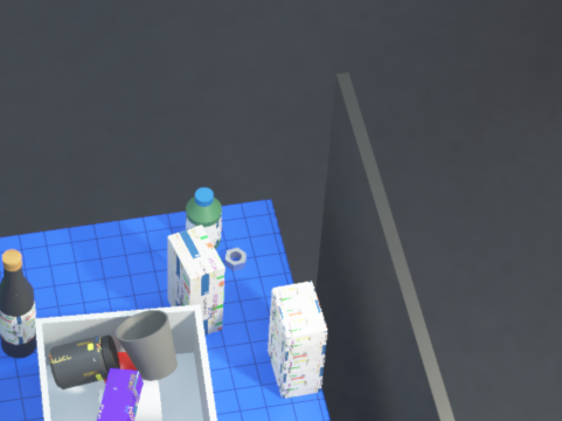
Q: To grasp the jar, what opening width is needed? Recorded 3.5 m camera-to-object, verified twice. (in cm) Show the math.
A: Depth = 350.0 cm, as given
Opposite edges: (79, 341), (89, 383)
Size in pixels = √((89 − 79)² + (383 − 341)²) = 43 px
Focal length ≈ 2280 px
True size = depth × size in pixels / focal length = 350.0 × 43 / 2280 = 6.6 cm
